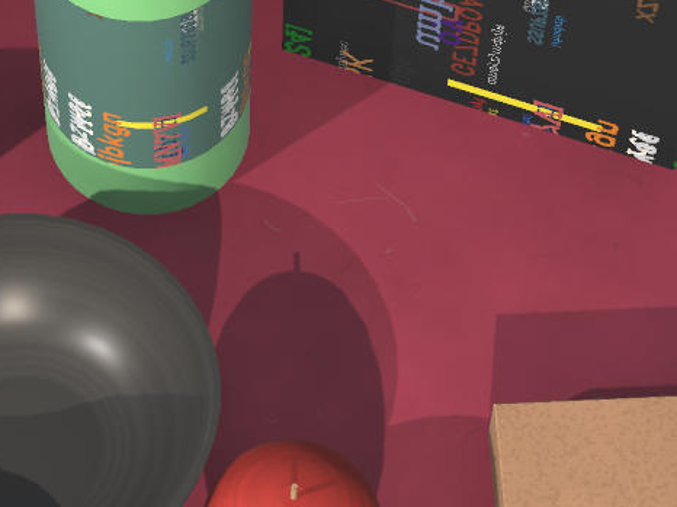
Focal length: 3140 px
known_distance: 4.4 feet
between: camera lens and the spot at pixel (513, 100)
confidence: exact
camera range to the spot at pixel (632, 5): 4.1 feet
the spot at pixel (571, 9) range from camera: 4.2 feet
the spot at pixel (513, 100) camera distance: 4.4 feet
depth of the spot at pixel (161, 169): 4.3 feet
